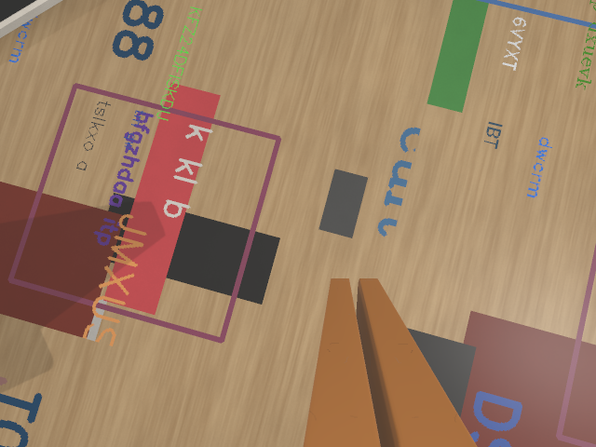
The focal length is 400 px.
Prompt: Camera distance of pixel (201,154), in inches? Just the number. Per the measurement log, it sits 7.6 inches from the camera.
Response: 7.6

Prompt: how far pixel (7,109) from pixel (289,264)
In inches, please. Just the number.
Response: 6.3

